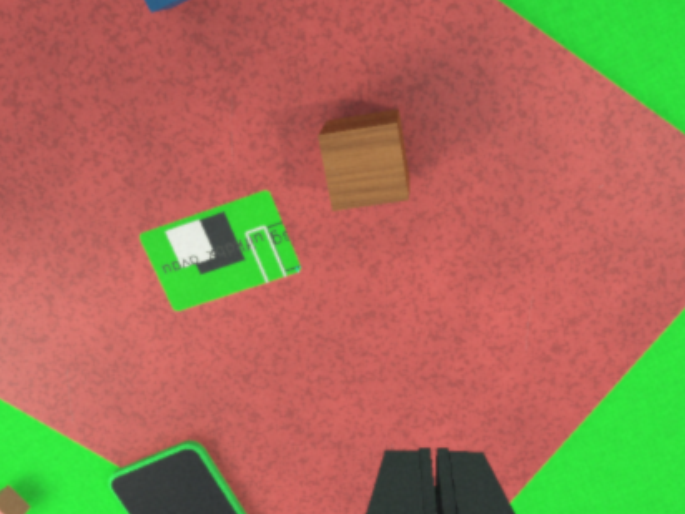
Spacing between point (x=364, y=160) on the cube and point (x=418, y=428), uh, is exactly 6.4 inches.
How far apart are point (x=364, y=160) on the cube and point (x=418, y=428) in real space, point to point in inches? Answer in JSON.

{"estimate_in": 6.4}

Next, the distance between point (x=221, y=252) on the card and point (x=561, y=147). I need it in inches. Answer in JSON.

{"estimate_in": 6.9}

